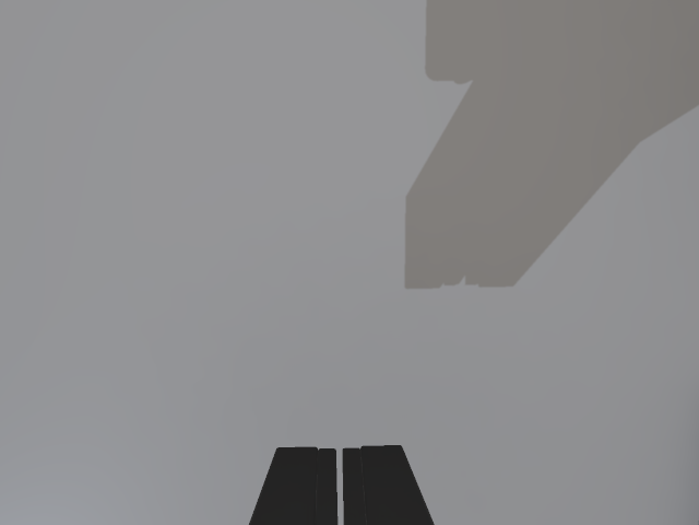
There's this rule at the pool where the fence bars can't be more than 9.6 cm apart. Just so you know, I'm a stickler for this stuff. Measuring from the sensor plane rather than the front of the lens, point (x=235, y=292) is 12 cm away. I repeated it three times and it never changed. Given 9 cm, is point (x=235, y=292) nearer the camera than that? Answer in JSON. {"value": false}
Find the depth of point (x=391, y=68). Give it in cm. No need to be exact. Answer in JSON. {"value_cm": 11}
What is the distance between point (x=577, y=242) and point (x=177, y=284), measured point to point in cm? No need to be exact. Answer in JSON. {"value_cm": 7}
